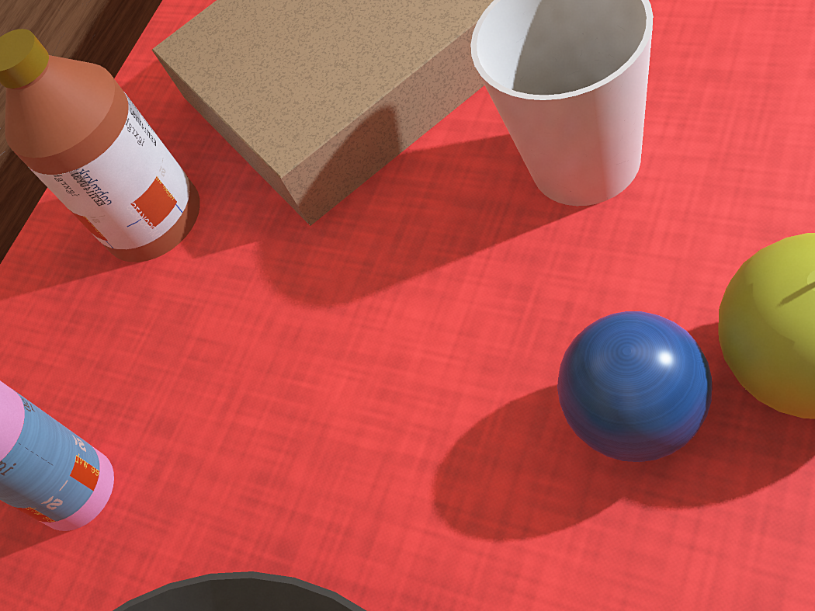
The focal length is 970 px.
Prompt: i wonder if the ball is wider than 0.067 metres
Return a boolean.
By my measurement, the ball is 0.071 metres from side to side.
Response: True

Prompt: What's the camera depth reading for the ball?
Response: It's 0.442 metres away.

